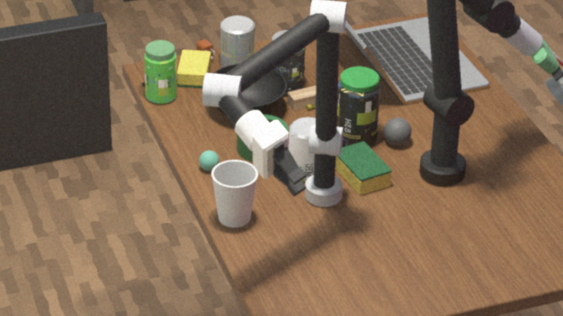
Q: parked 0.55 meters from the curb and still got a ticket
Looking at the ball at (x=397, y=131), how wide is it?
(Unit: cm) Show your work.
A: Distance from the camera ≈ 324.1 cm
Endpoints: (383, 131), (411, 131)
Size in pixels = 411 - 383 = 28 px
Focal length ≈ 1610 px
Actual size = distance from the camera * size in pixels / focal length = 324.1 * 28 / 1610 = 5.6 cm
